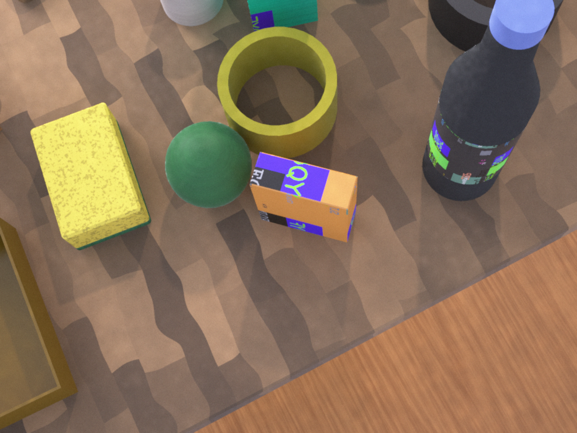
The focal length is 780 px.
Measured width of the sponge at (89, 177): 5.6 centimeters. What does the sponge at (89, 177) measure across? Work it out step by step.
Physical span ≈ 5.6 cm (as stated)
No estimate is needed, so the answer is 5.6 cm.
